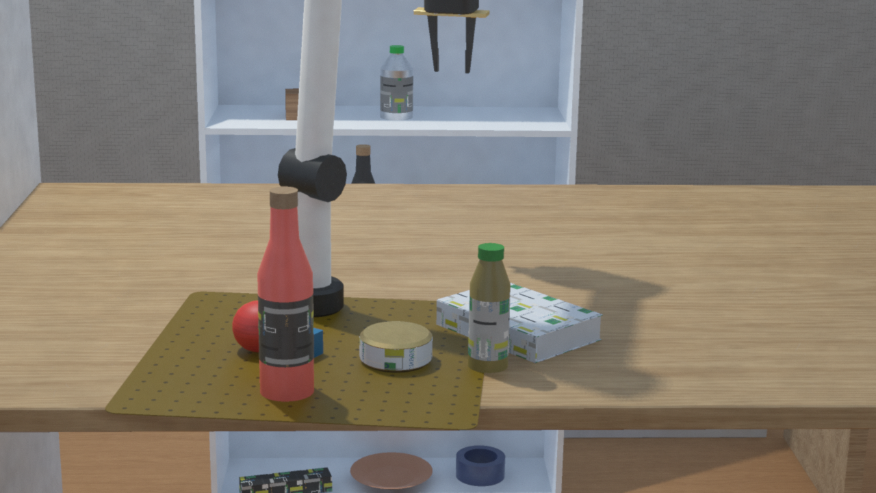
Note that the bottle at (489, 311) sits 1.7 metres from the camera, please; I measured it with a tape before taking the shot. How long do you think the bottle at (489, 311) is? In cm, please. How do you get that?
Depth: about 170.0 cm (given)
Edge pixels: (487, 372), (491, 243)
Apparent span = sqrt((491 - 487)^2 + (372 - 243)^2) = 129 px
Focal length: about 1430 px
Real span = depth * apparent span / focal length = 170.0 * 129 / 1430 = 15.3 cm
